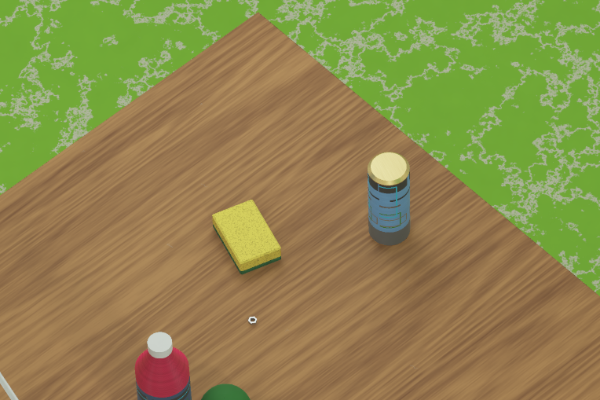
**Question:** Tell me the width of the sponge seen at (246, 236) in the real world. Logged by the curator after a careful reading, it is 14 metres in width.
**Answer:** That 14 metres doesn't fit this picture. I'd estimate 0.06 metres.

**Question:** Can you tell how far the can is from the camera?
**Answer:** Roughly 5.41 metres from the viewpoint.

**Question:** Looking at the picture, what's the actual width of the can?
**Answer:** 0.05 metres wide.

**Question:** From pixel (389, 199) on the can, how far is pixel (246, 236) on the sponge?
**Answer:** Roughly 0.2 metres in a straight line.

